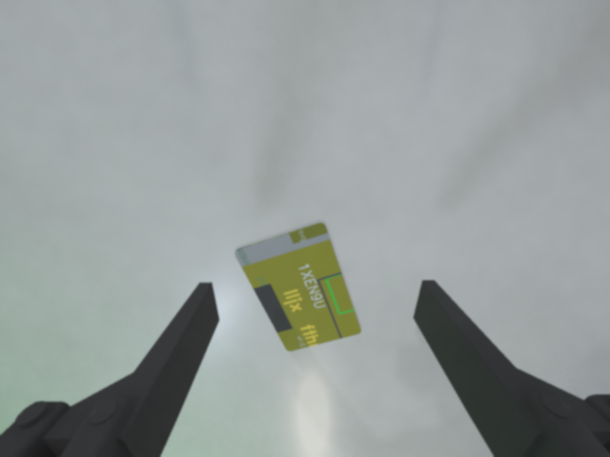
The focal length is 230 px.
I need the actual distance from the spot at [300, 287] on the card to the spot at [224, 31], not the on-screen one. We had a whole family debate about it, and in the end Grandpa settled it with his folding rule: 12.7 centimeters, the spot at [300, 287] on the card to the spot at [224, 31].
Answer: 12.7 centimeters
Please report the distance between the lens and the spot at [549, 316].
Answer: about 15.3 centimeters
